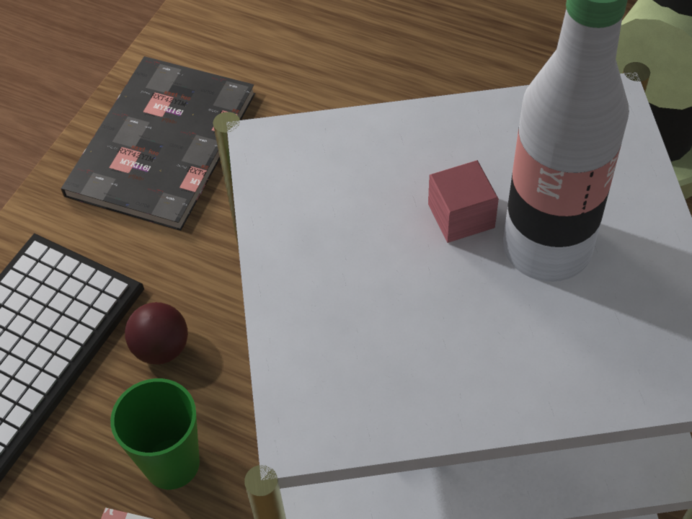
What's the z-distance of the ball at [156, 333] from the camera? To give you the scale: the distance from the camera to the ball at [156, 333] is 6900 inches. 6900 inches can't be right. It looks like about 39.7 inches.
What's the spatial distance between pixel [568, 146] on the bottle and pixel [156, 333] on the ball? 19.5 inches or so.
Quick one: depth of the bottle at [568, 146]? About 24.8 inches from the camera.
